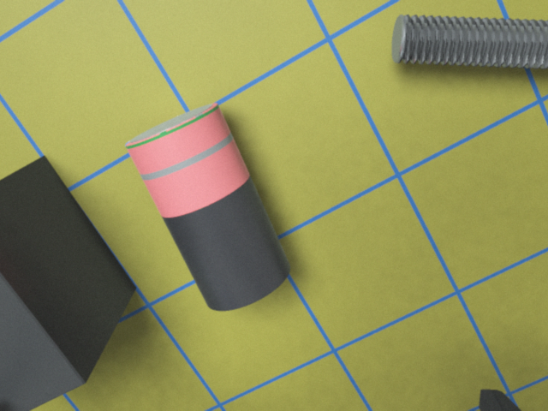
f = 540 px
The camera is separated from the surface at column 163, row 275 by 6.6 inches.
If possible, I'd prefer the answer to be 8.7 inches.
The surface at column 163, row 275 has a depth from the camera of 6.6 inches.
